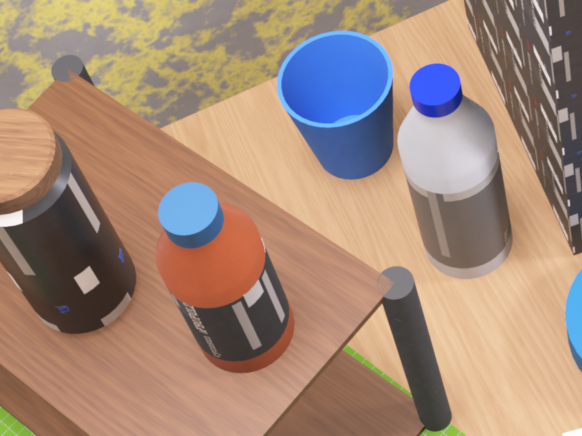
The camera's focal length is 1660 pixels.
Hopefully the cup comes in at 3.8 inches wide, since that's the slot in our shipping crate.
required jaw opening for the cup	2.9 inches
